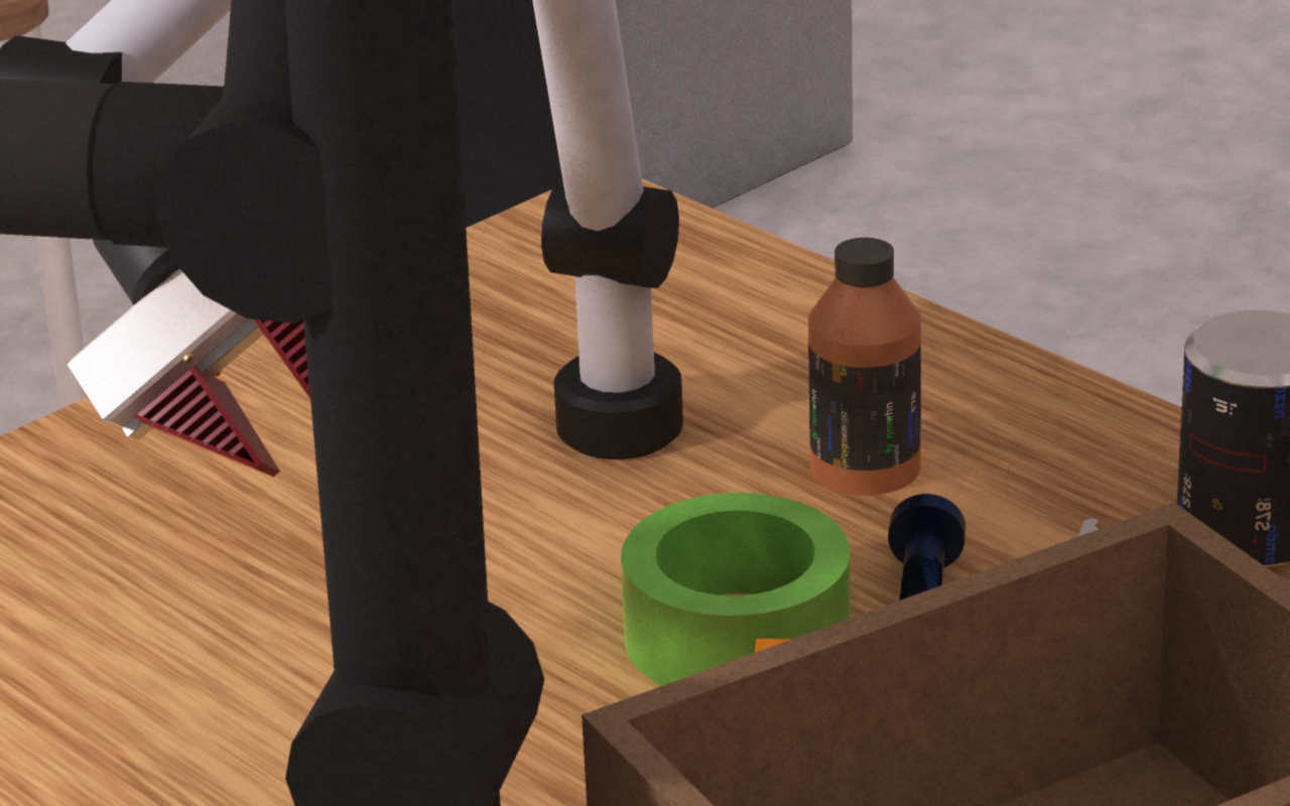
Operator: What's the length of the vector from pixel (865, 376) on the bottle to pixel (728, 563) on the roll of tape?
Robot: 0.4 feet
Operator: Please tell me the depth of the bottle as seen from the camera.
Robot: 5.6 feet
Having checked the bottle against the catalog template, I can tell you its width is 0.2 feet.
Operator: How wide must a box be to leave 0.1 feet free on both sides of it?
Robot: 0.4 feet
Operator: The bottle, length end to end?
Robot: 0.5 feet
